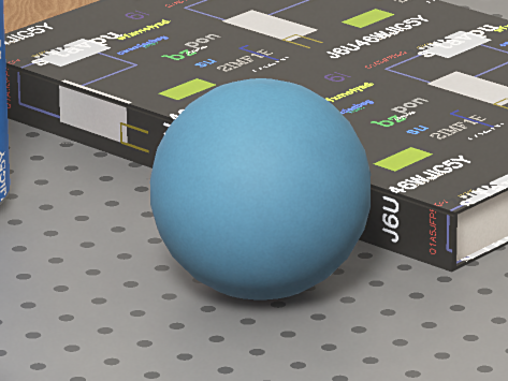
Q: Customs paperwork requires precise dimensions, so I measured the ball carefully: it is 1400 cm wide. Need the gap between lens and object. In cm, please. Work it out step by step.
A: 1400 cm can't be right, so I'll go by the picture.
Physical size: about 5.5 cm
Endpoints: (150, 188), (369, 188)
Size in the image = 369 - 150 = 219 px
Focal length: about 3230 px
Depth = focal length * physical size / size in the image = 3230 * 5.5 / 219 = 81.1 cm
